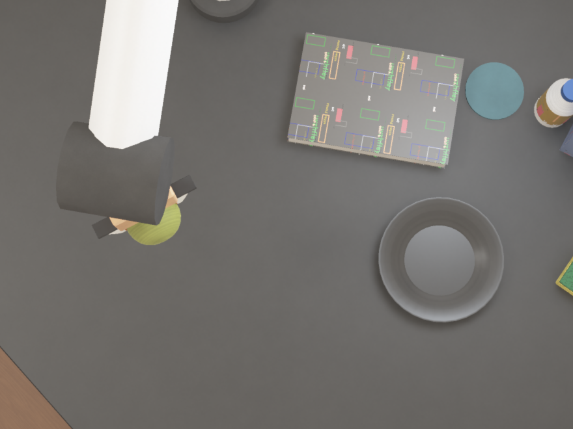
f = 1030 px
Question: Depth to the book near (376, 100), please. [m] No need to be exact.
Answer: 1.5

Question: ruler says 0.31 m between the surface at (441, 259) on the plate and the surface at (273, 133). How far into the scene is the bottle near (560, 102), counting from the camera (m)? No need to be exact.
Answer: 1.44

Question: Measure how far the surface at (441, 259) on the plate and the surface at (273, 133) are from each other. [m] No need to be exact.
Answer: 0.31

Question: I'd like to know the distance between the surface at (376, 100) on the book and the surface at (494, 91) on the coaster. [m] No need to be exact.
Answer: 0.18

